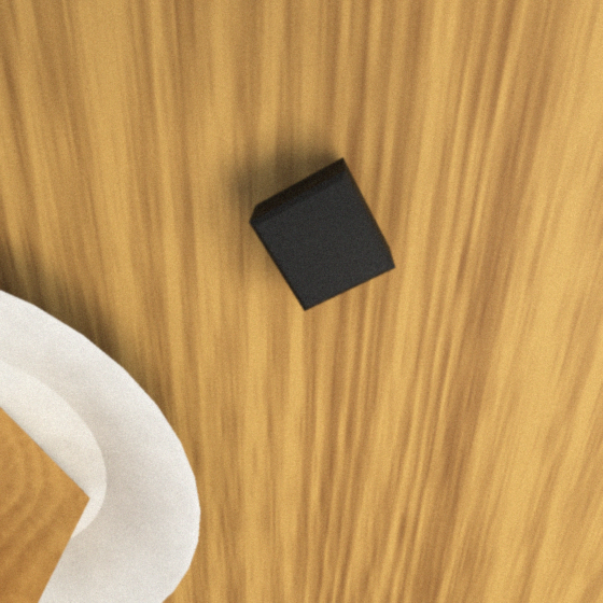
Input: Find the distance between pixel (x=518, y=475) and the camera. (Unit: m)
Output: Approximately 0.19 m.
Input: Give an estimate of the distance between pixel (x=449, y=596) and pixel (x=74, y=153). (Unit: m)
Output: Approximately 0.22 m.
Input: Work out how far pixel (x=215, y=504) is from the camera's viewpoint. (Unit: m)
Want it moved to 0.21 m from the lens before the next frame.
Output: Approximately 0.2 m.
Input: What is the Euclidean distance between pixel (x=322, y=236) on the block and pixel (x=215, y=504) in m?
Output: Approximately 0.12 m.
